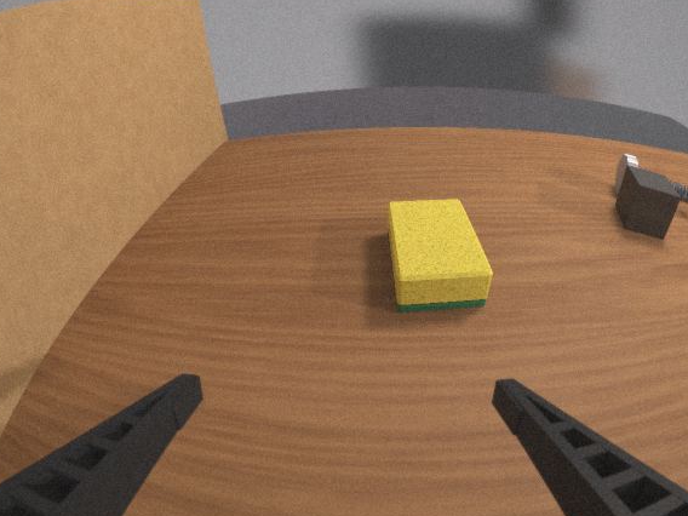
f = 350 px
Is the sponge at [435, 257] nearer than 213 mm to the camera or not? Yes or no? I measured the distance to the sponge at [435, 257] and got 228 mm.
No

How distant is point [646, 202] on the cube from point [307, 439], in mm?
368 mm

